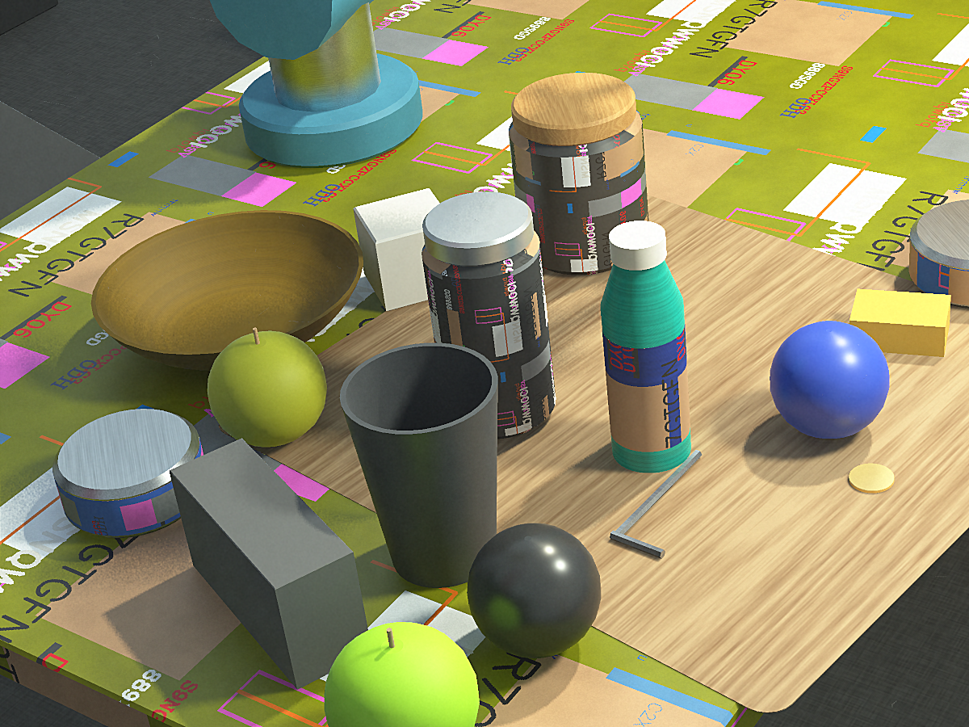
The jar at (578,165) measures 3.4 inches across.
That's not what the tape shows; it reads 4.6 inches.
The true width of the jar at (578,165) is 4.6 inches.
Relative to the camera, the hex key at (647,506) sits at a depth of 52.9 inches.
